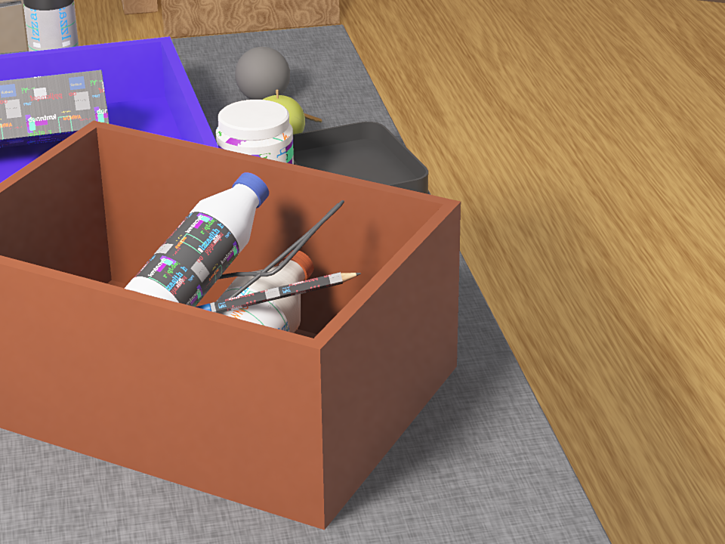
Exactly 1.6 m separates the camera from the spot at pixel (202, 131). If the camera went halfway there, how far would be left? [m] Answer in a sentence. That would be 0.8 m.
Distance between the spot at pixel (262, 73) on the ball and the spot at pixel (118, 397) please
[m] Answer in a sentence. I get 0.64 m.
